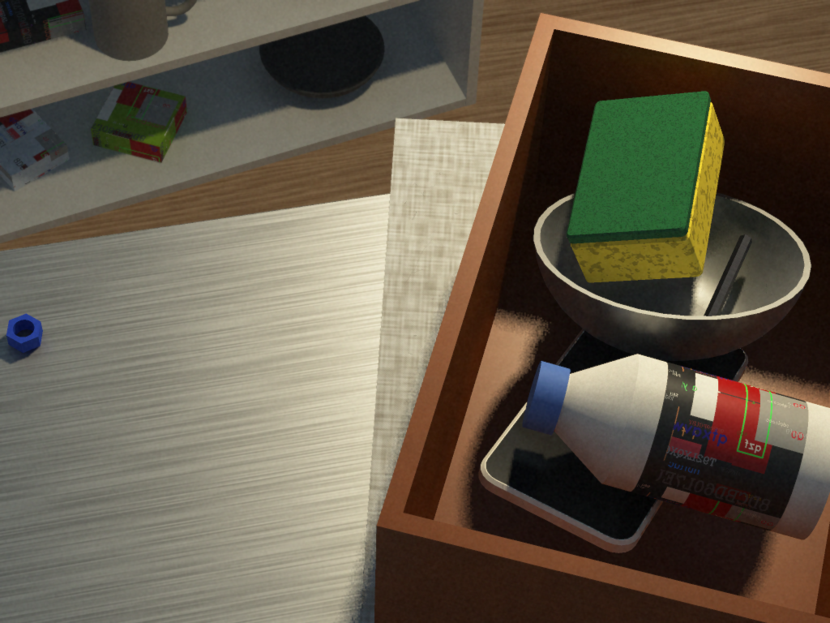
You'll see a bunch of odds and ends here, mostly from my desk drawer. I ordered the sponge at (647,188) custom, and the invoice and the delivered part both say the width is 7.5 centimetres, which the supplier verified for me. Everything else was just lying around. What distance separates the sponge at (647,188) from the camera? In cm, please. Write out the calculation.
Physical size = 7.5 cm (given)
Edge pixels: (579, 175), (714, 197)
Apparent size = sqrt((714 - 579)^2 + (197 - 175)^2) = 137 px
Focal length: about 1960 px
Depth = focal length * physical size / apparent size = 1960 * 7.5 / 137 = 107.3 cm
